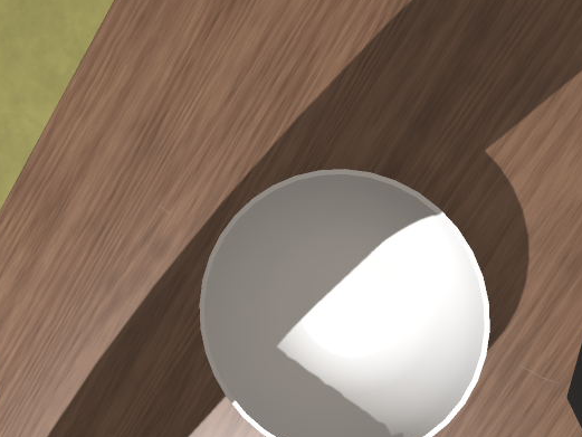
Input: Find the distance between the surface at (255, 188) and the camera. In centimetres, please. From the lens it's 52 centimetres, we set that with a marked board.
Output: 52 centimetres.
